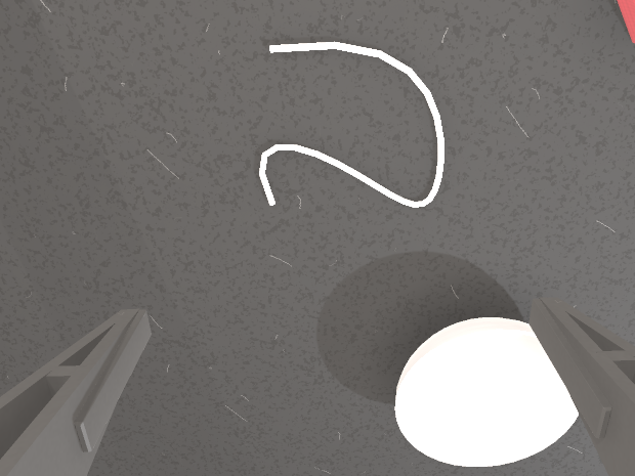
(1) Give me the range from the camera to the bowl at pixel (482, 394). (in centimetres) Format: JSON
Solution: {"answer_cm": 43.5}
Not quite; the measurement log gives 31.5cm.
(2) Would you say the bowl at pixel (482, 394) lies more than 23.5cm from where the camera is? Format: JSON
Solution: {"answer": true}
